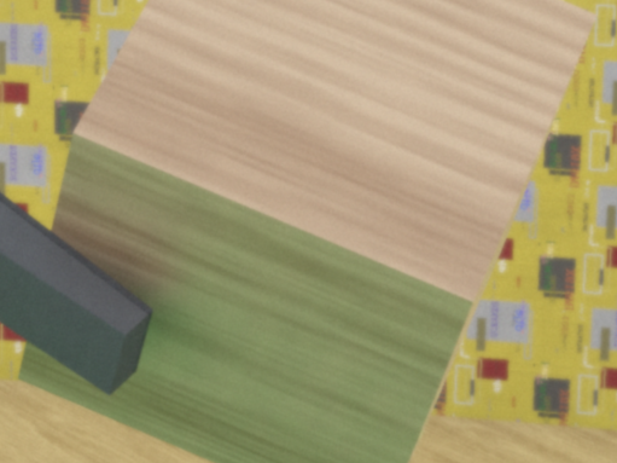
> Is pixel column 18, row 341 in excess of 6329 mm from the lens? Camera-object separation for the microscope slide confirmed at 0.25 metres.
no
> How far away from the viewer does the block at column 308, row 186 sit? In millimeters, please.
358 mm
